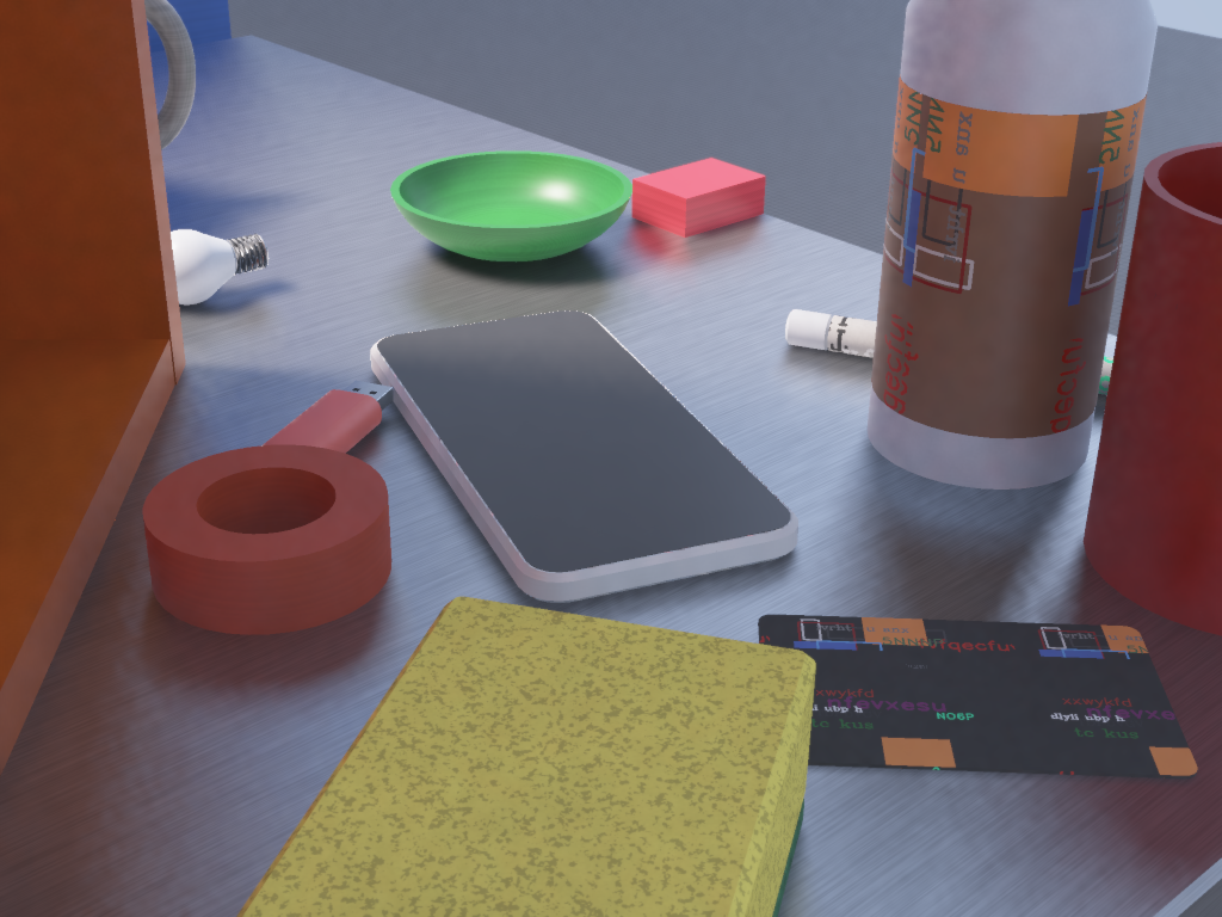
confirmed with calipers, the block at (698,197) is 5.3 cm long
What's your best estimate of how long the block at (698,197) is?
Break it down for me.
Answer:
Actual span = 5.3 cm (given)
Answer: 5.3 cm
